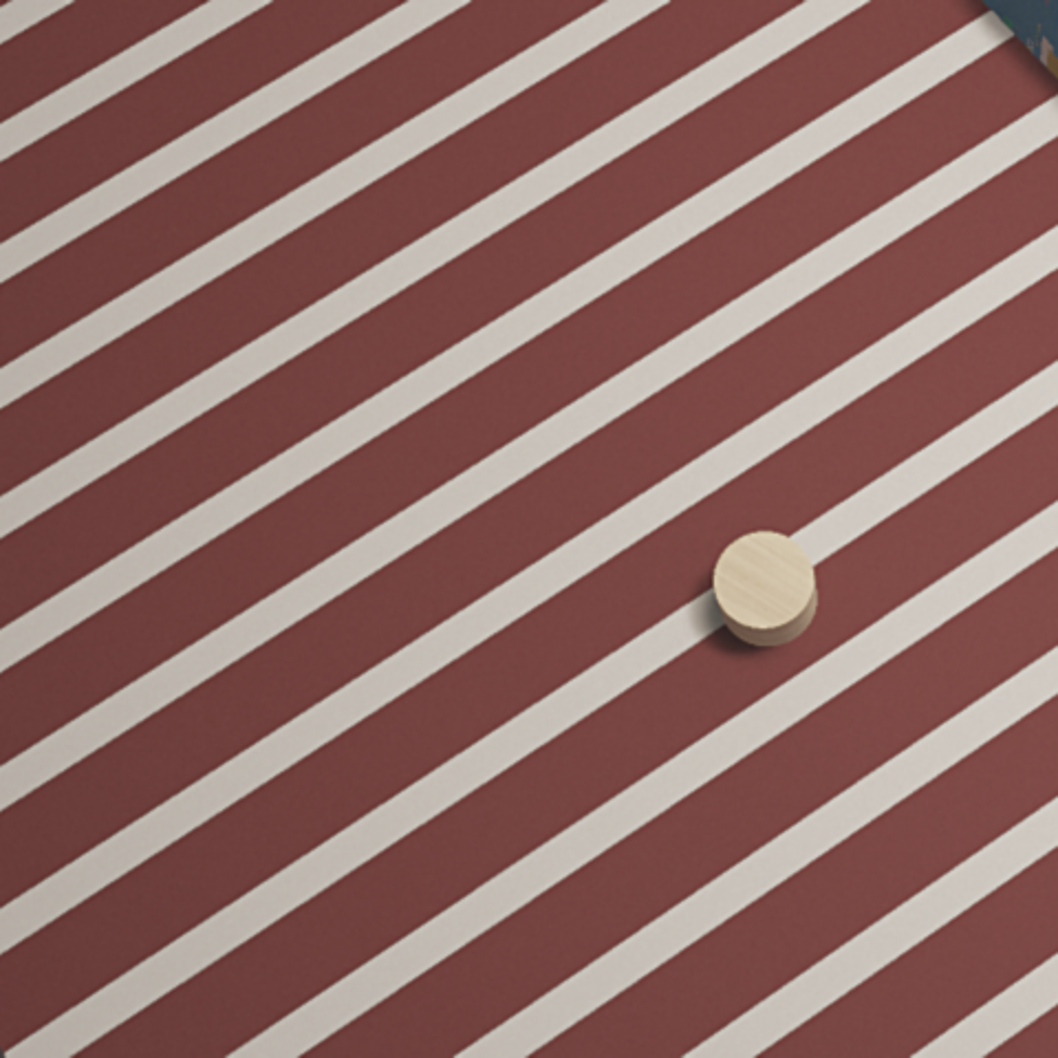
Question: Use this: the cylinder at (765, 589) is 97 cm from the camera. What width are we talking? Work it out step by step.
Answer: Distance from the camera ≈ 97.0 cm (from the question)
Edge pixels: (715, 589), (814, 589)
Size in pixels = 814 − 715 = 99 px
Focal length ≈ 2570 px
Actual size = distance from the camera × size in pixels ÷ focal length = 97.0 × 99 ÷ 2570 = 3.7 cm
